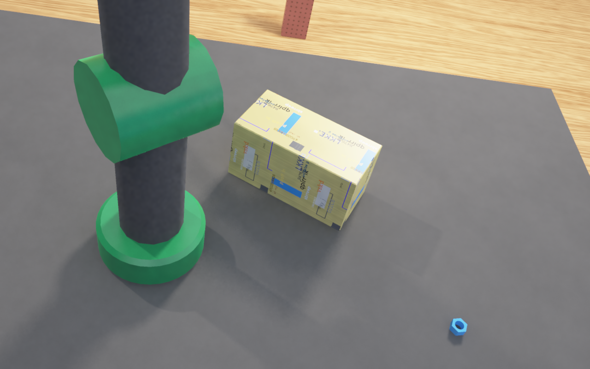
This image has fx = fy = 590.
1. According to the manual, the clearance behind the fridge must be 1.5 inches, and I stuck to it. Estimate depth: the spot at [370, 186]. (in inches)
about 24.3 inches
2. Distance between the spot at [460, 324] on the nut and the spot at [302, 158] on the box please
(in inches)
about 8 inches
